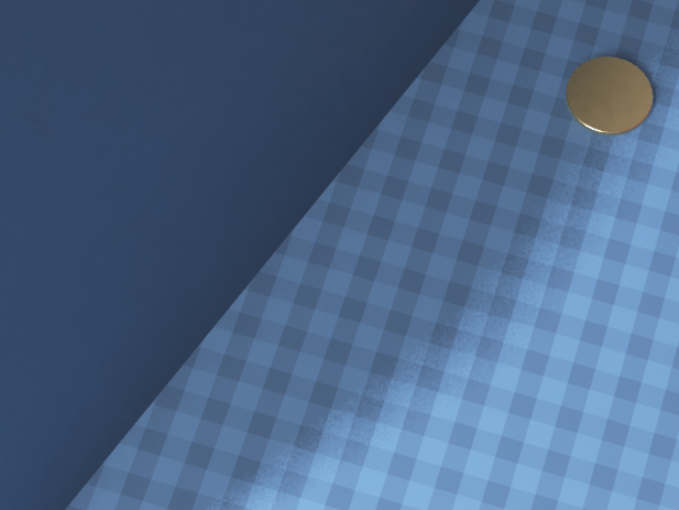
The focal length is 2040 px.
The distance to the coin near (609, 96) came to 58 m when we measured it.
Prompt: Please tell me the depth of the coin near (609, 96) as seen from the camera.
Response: That 58 m doesn't fit this picture. I'd estimate 57.7 cm.

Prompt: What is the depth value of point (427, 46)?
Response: Approx. 57.4 cm

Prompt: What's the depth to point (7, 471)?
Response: Approx. 47.7 cm

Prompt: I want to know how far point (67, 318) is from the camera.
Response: Approx. 45.4 cm

